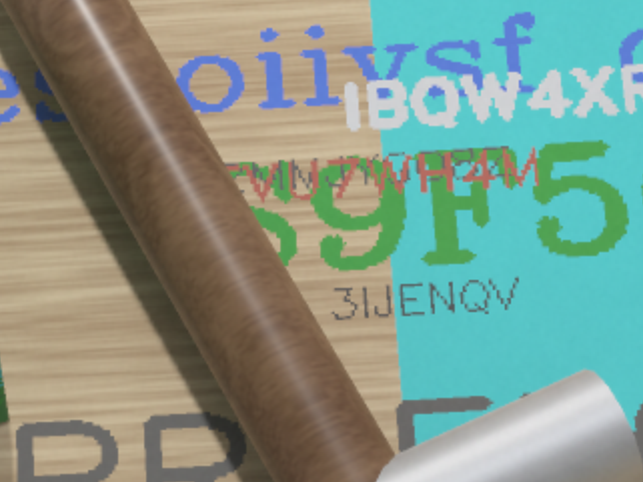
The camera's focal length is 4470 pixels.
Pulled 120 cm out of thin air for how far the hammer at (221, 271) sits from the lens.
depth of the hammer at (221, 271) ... 93 cm
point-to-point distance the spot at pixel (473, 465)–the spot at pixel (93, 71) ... 13 cm
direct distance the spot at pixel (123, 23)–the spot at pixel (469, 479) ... 13 cm
